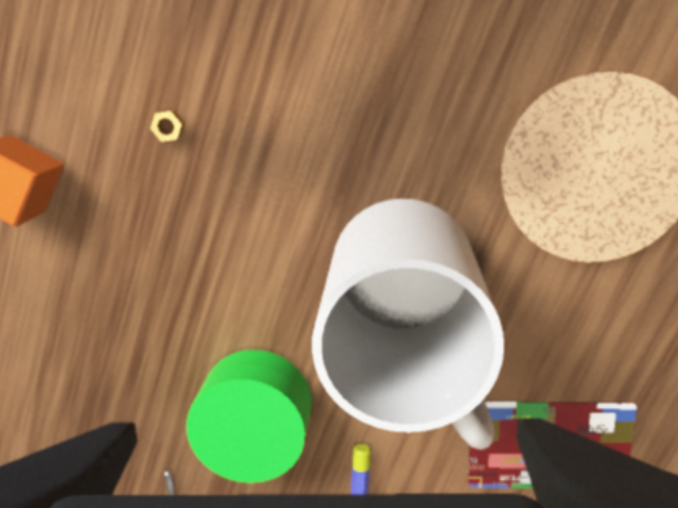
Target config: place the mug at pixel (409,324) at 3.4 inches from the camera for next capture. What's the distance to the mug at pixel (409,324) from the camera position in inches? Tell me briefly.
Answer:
The mug at pixel (409,324) sits 13.1 inches from the camera.
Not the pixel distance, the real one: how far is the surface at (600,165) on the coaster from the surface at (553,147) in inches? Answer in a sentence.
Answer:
The straight-line distance between the surface at (600,165) on the coaster and the surface at (553,147) is 0.9 inches.
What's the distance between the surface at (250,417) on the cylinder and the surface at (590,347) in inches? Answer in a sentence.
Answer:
The Euclidean distance from the surface at (250,417) on the cylinder to the surface at (590,347) measures 6.9 inches.
